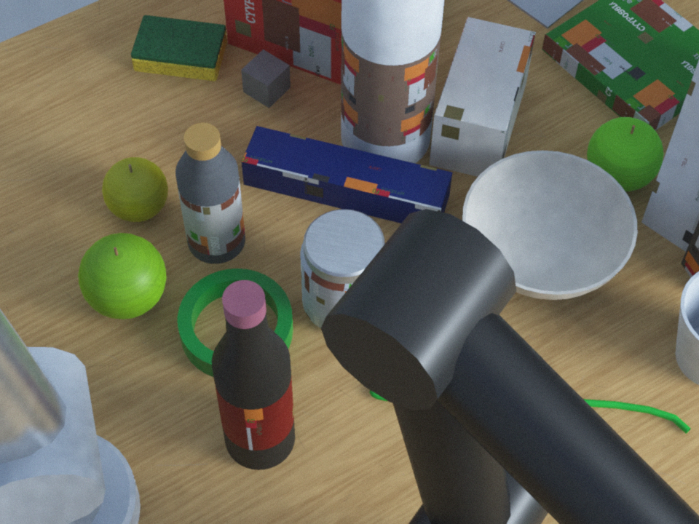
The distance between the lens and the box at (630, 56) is 130.3 cm.
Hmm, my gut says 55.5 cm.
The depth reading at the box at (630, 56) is 130.3 cm.
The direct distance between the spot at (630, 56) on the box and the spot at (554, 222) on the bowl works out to 20.9 cm.
